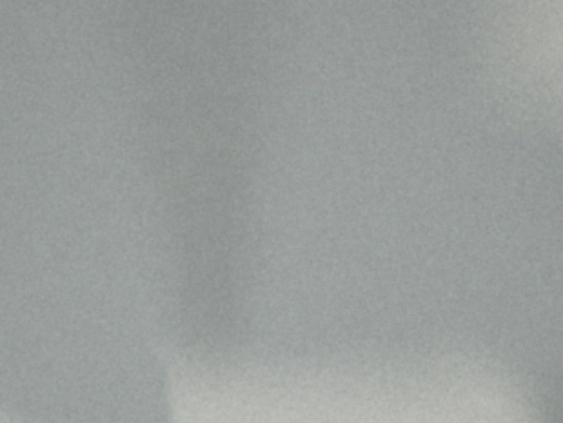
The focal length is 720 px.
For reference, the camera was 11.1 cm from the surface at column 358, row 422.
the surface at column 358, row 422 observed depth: 11.1 cm
